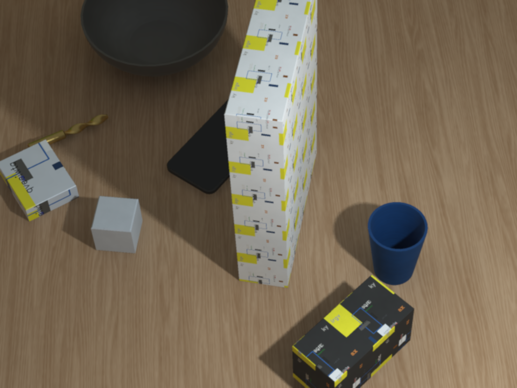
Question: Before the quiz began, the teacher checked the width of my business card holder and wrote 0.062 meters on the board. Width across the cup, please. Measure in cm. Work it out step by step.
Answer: Distance ≈ 142.2 cm
Edges: (370, 243), (423, 243)
Size in pixels = 423 - 370 = 53 px
Focal length ≈ 1250 px
Real size = distance * size in pixels / focal length = 142.2 * 53 / 1250 = 6.0 cm
